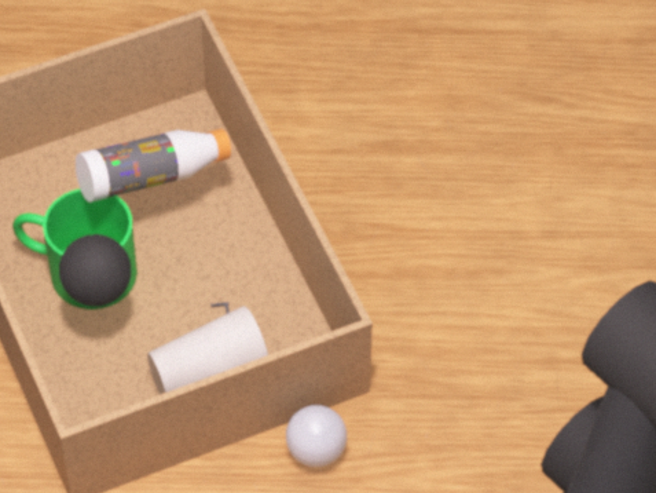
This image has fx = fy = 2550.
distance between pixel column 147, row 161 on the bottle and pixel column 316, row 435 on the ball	31 centimeters
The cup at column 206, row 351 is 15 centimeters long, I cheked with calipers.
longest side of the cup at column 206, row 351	15 centimeters
